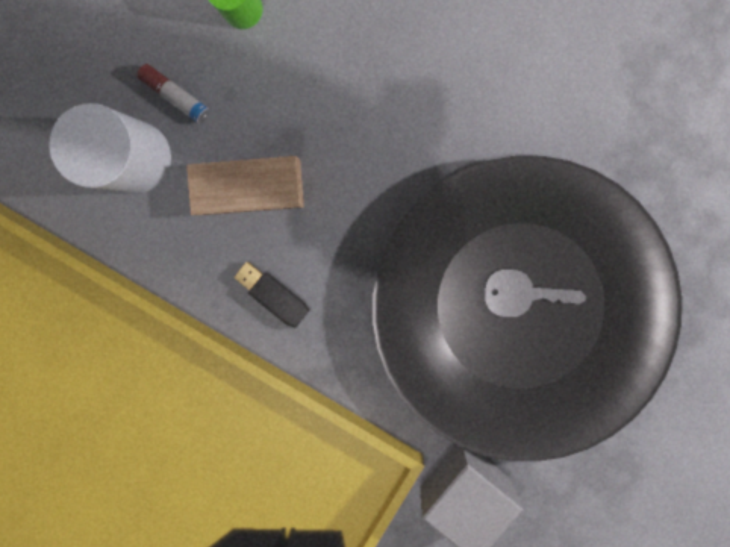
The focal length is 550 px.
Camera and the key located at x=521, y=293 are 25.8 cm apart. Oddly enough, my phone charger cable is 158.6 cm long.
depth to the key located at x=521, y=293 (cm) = 25.8
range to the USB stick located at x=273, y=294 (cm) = 26.5
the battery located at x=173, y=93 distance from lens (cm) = 25.9
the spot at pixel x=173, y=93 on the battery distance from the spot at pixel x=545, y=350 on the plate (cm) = 21.4
